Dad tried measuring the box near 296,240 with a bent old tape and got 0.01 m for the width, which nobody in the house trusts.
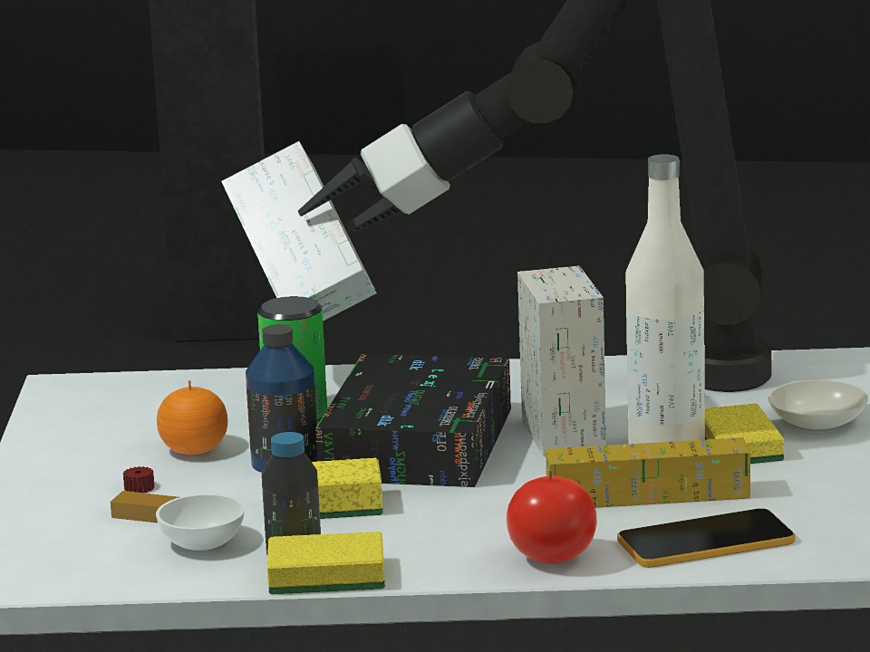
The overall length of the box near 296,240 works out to 0.18 m.
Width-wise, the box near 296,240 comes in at 0.09 m.
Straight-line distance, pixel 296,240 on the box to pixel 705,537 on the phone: 0.61 m.
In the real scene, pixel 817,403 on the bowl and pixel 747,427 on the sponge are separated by 0.14 m, point to point.
